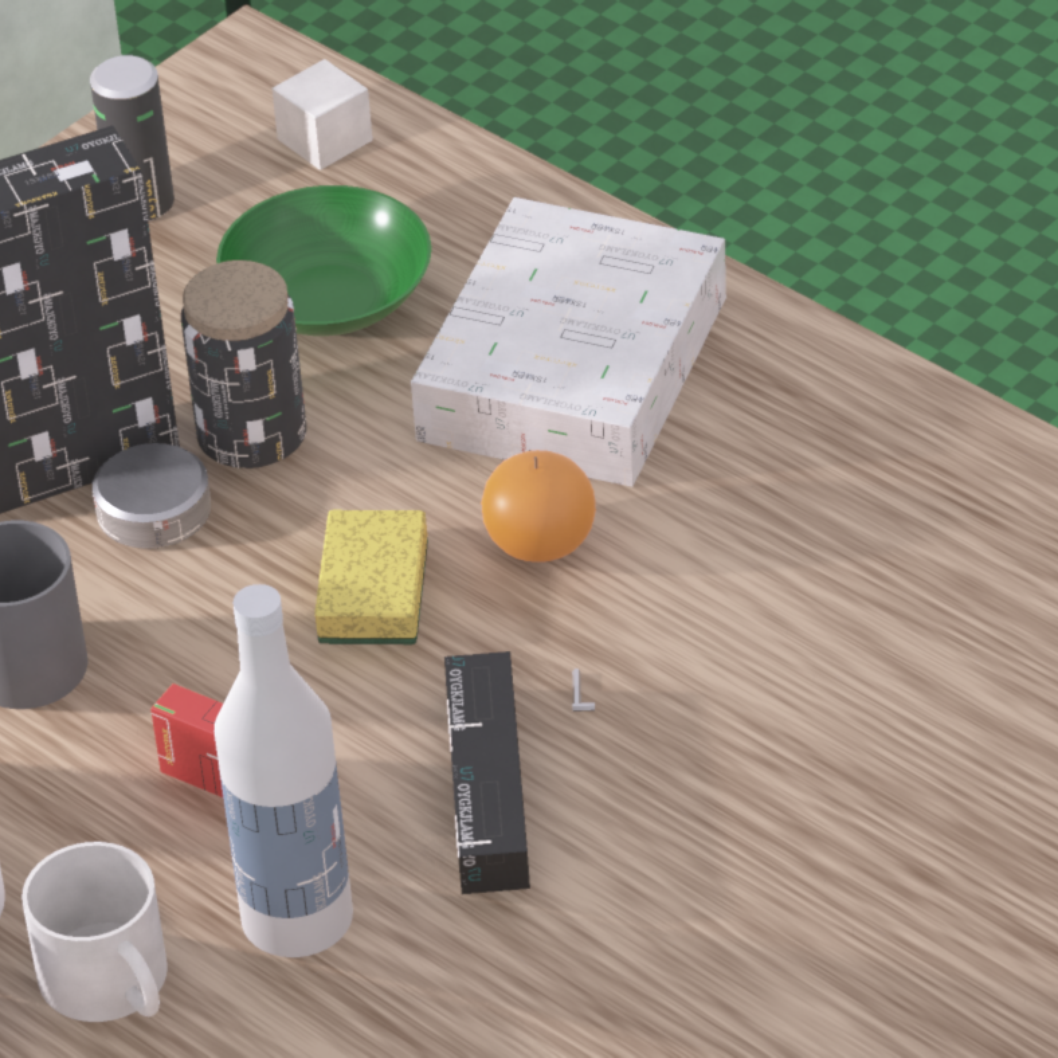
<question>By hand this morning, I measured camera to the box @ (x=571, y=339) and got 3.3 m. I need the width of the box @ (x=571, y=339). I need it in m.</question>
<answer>About 0.19 m</answer>
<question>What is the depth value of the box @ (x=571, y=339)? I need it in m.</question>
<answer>3.3 m</answer>
